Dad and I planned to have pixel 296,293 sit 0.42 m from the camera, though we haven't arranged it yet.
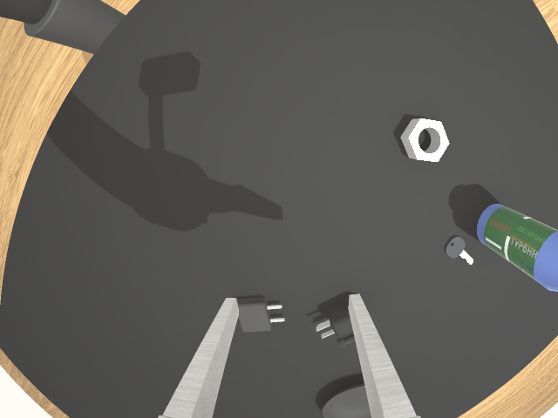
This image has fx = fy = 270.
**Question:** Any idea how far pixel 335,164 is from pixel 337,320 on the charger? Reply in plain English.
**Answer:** It's about 0.159 m.

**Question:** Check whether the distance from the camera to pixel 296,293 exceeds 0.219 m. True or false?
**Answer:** True

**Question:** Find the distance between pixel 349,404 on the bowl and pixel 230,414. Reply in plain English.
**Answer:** Estimated: 0.203 m.

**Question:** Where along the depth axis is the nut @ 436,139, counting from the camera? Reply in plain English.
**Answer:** 0.219 m, roughly.

